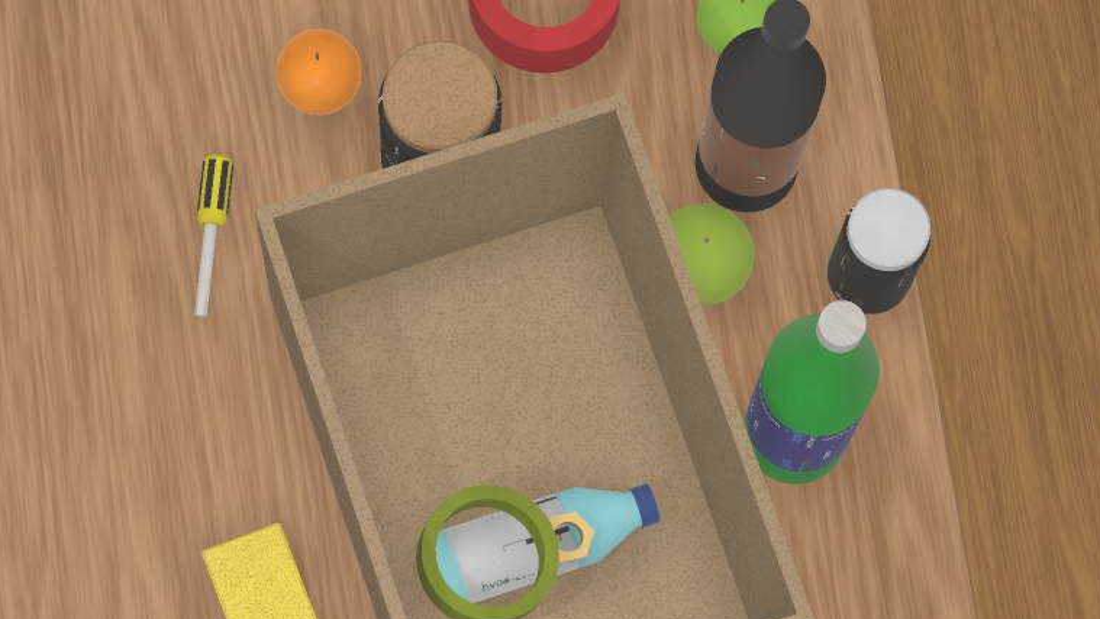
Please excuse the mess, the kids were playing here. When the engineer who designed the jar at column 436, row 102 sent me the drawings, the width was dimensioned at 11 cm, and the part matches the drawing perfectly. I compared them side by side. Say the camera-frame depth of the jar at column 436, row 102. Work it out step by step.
Real size ≈ 11.0 cm (your figure)
Edges: (379, 113), (494, 77)
Size in pixels = √((494 − 379)² + (113 − 77)²) = 121 px
Focal length ≈ 3410 px
Depth = focal length × real size / size in pixels = 3410 × 11.0 / 121 = 310.0 cm
